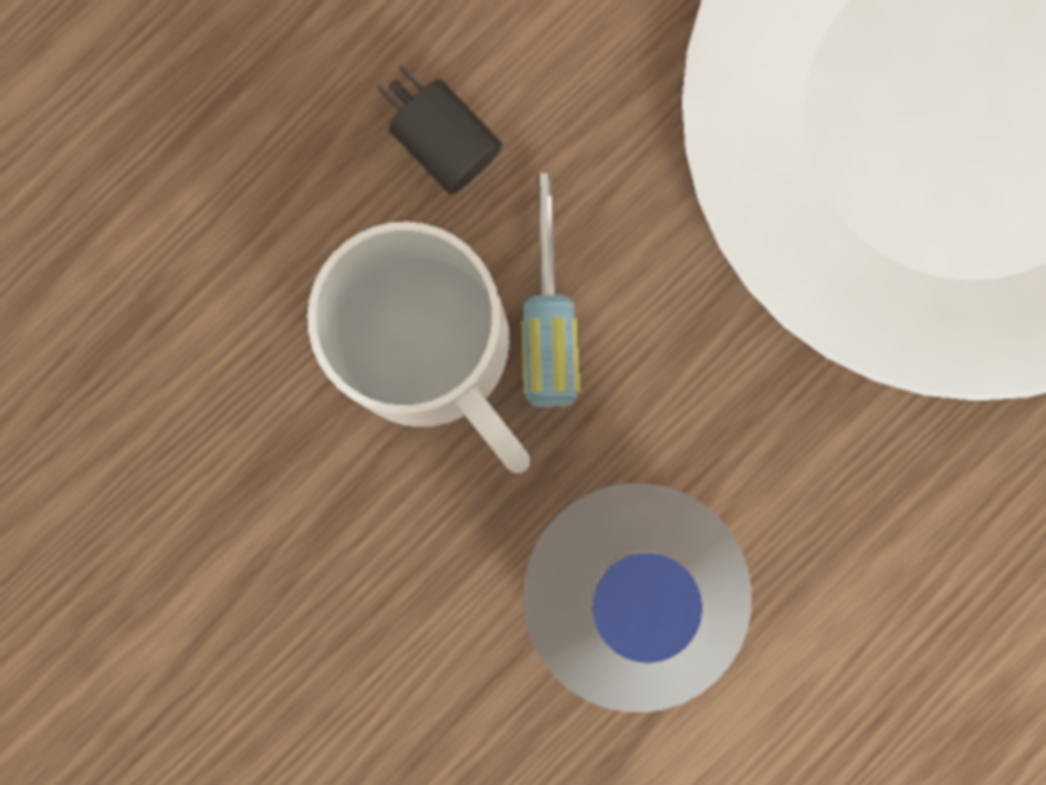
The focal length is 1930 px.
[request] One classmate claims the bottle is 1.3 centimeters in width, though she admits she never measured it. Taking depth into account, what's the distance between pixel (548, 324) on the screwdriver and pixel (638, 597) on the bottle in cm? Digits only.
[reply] 30
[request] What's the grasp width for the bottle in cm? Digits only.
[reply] 7.4
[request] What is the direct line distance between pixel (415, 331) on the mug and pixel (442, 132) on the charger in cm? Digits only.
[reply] 8.6
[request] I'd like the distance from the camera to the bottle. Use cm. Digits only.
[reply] 52.6
